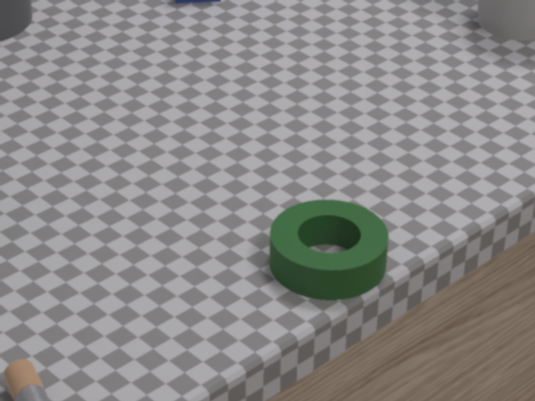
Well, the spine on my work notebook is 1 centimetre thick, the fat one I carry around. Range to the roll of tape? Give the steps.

Physical span ≈ 5.8 cm
Edges: (270, 249), (386, 249)
Span in the image = 386 - 270 = 116 px
Focal length ≈ 1510 px
Depth = focal length · physical span / span in the image = 1510 · 5.8 / 116 = 75.5 cm
